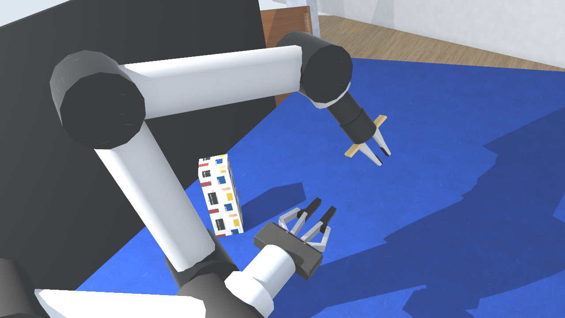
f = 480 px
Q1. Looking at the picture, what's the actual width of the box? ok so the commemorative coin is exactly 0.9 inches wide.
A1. Around 2.9 inches

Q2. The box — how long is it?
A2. Around 7.8 inches

